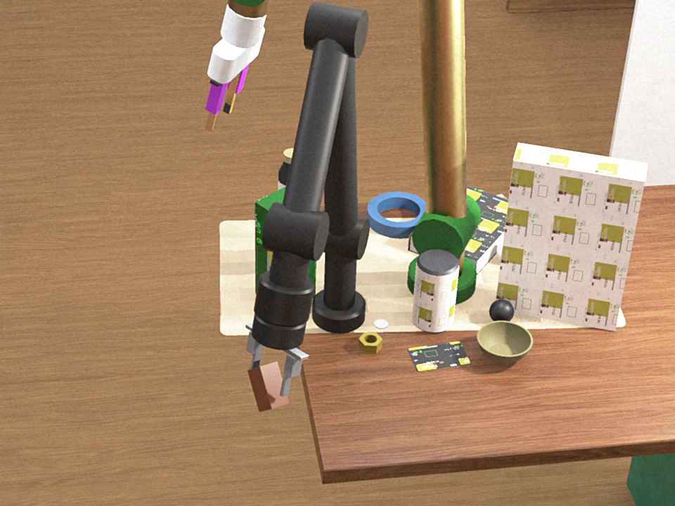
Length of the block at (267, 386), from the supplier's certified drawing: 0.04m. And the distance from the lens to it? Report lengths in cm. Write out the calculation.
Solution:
Actual span = 4.0 cm (as stated)
Endpoints: (262, 365), (274, 407)
Apparent span = √((274 − 262)² + (407 − 365)²) = 44 px
Focal length ≈ 1380 px
Distance = focal length × actual span ÷ apparent span = 1380 × 4.0 ÷ 44 = 125.5 cm
